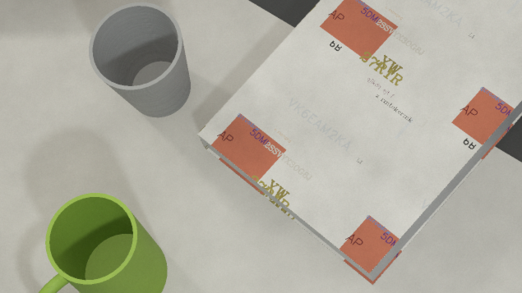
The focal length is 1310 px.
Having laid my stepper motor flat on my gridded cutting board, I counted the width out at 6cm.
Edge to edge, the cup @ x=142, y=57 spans 9.2cm.
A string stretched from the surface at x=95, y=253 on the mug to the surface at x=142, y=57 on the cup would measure 16cm.
